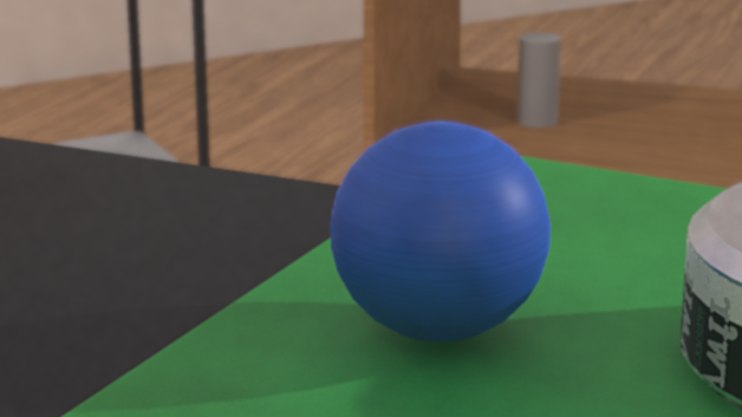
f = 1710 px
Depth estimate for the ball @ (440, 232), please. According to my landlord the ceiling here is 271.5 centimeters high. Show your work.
Physical size ≈ 4.9 cm
Edge pixels: (331, 231), (550, 231)
Apparent size = 550 - 331 = 219 px
Distance from the camera = focal length * physical size / apparent size = 1710 * 4.9 / 219 = 38.3 cm
